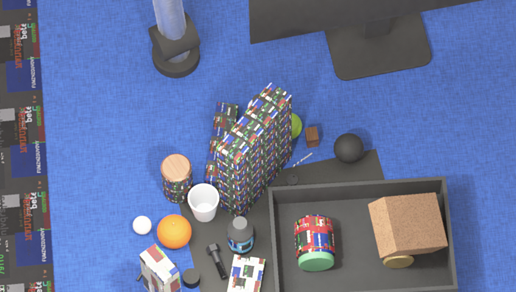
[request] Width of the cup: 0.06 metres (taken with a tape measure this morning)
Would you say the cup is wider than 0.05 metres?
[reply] yes
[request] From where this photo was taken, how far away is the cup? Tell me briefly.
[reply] Measured from the camera, the cup is 4.64 metres away.
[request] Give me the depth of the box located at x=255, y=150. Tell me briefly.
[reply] Along the camera's viewing axis, the box located at x=255, y=150 is 4.43 metres out.
